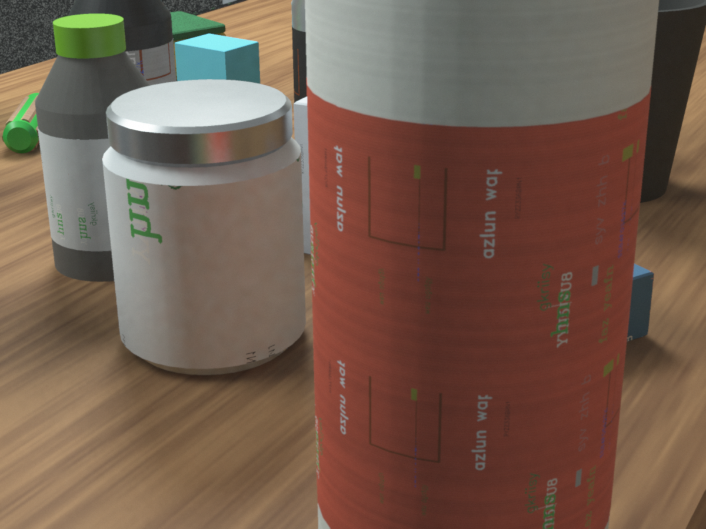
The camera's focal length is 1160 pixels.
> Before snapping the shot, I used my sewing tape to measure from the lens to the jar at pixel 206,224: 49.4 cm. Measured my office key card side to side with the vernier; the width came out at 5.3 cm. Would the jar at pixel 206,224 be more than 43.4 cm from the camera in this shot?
Yes.
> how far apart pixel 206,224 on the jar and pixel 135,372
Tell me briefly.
8.6 cm
